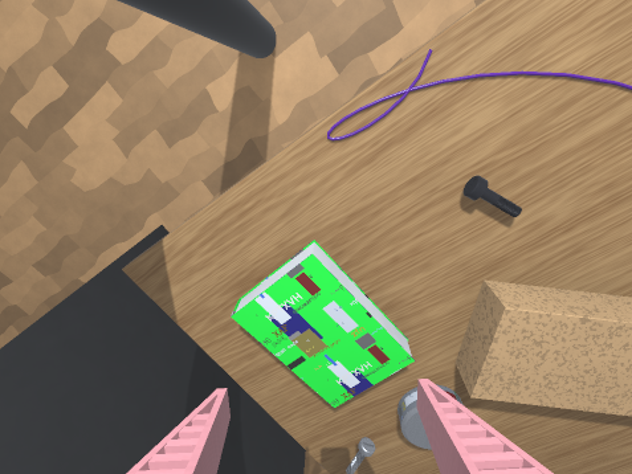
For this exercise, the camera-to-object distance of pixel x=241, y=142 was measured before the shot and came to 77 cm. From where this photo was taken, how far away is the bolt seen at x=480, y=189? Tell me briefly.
Depth: 25.6 cm.
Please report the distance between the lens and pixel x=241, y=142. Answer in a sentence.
The depth is 77 cm.
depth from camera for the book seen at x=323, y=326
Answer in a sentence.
That's 30.1 cm.
